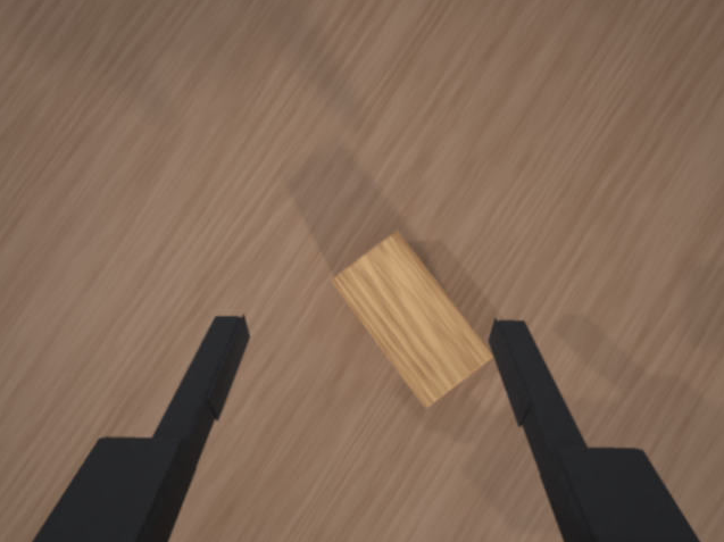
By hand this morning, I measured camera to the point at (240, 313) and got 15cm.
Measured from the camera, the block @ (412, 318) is 12.1cm away.
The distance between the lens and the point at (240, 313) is 15cm.
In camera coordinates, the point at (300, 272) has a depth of 15cm.
